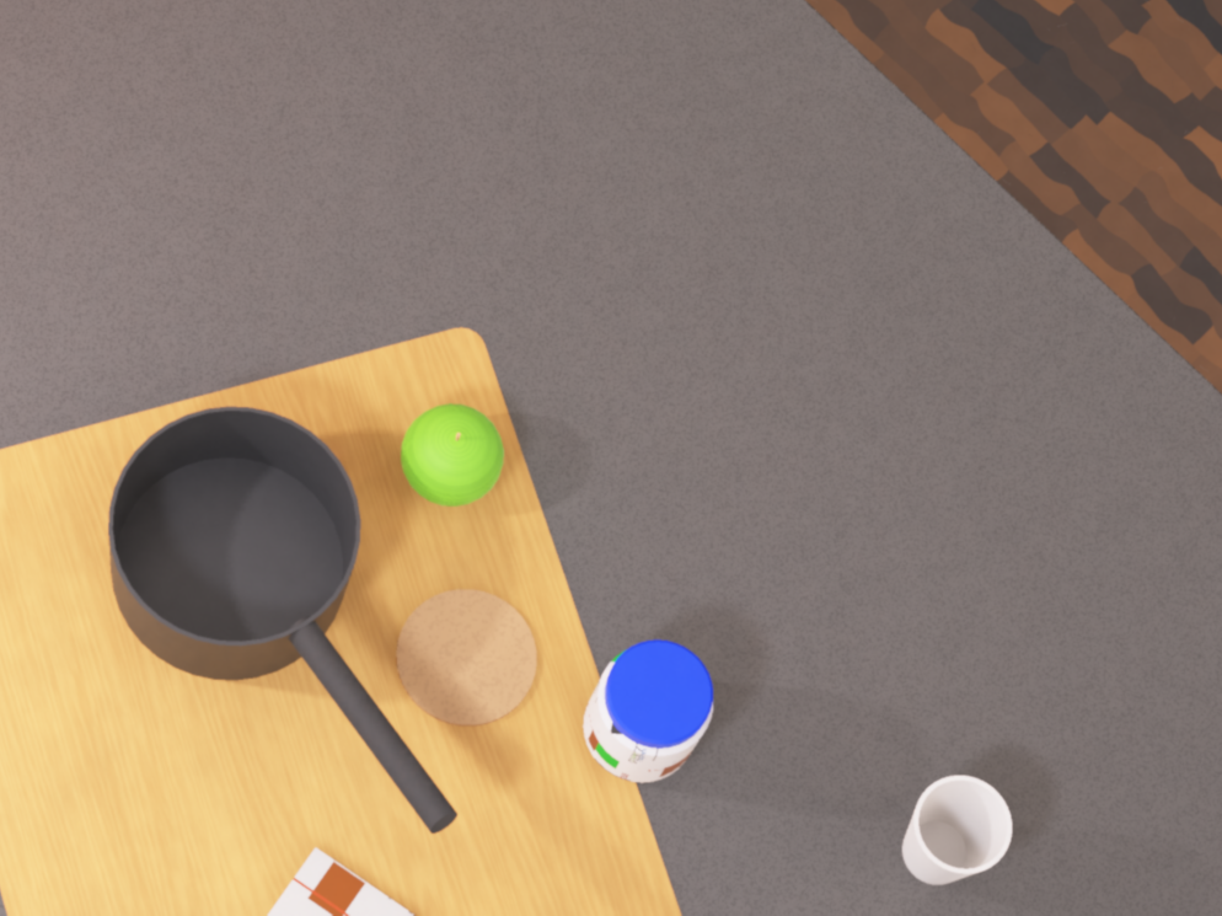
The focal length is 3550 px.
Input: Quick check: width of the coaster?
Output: about 0.1 meters
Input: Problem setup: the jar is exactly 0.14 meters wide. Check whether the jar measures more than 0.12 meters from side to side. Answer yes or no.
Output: yes
